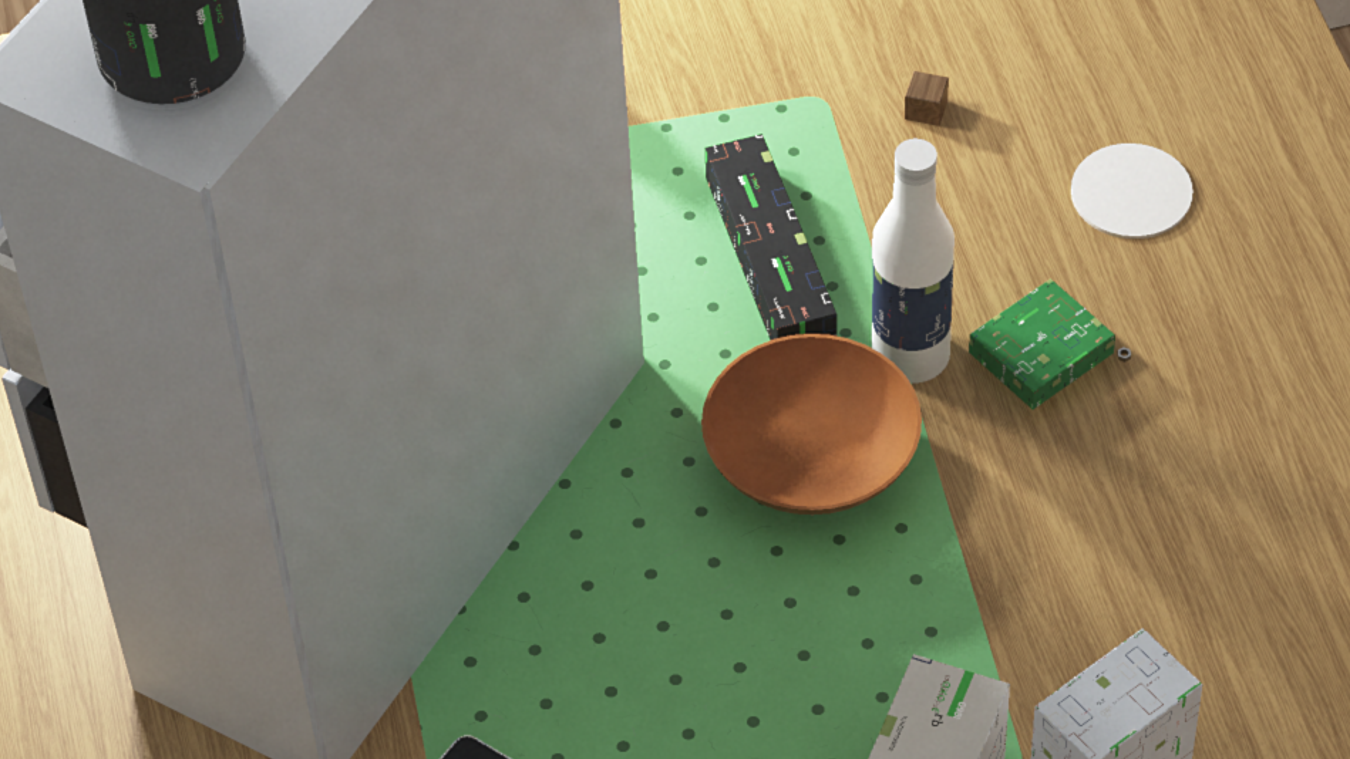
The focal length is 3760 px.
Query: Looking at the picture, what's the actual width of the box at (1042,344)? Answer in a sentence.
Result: The box at (1042,344) measures 0.3 ft across.
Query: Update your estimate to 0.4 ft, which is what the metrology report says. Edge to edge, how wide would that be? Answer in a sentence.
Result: For the box at (1042,344), the width is 0.4 ft.
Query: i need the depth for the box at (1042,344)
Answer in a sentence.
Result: The box at (1042,344) is at a depth of 12.7 ft.
